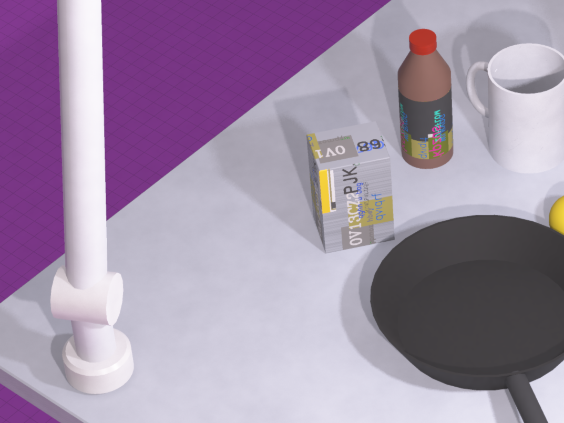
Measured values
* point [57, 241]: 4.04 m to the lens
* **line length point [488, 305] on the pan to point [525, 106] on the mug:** 0.24 m
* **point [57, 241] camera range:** 4.04 m
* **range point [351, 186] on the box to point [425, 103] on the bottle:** 0.15 m
